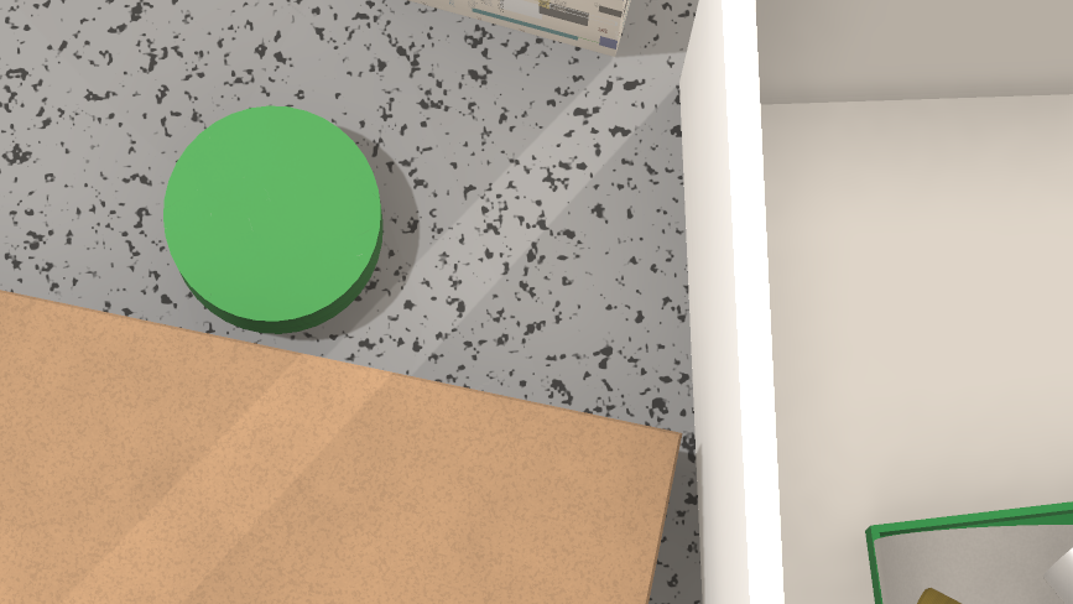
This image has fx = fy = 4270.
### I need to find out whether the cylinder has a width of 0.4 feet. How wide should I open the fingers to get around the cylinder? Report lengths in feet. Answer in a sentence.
The cylinder measures 0.2 feet across.

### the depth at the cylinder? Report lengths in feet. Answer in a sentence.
The z-distance from the camera to the cylinder is 4.1 feet.

